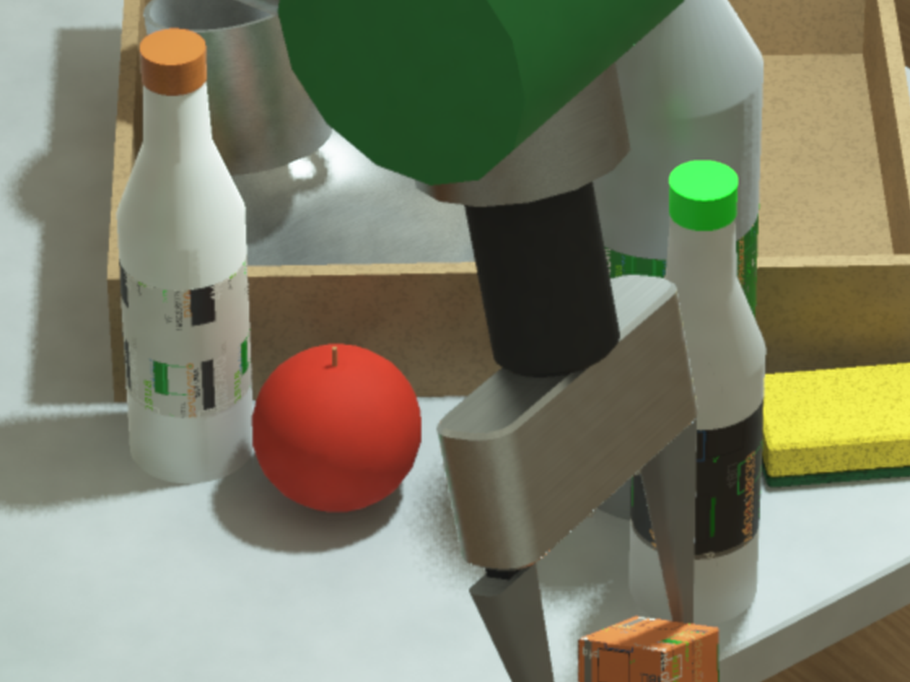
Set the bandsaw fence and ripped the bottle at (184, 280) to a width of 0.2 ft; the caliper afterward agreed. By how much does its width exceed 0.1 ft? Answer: 0.1 ft
